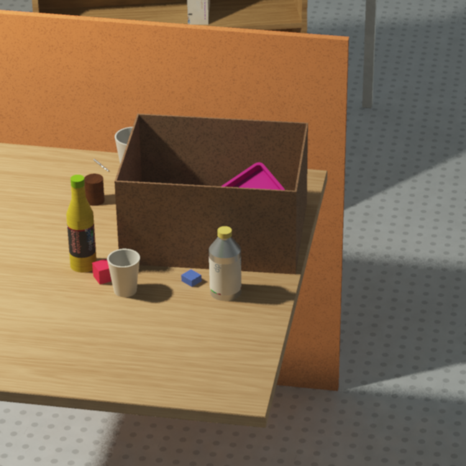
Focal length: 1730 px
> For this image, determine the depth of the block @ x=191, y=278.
3.82 meters
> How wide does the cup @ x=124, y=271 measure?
0.06 meters
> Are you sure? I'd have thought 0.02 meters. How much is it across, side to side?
0.06 meters
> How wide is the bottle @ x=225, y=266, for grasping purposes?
0.07 meters
